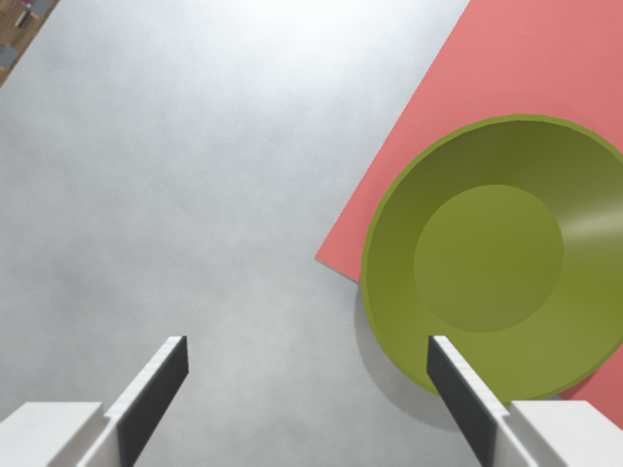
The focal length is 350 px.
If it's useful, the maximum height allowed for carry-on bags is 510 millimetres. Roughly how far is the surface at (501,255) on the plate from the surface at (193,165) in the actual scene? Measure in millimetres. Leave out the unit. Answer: 177
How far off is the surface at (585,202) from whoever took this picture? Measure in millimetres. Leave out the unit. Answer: 183
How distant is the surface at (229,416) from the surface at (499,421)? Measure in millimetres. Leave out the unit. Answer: 185
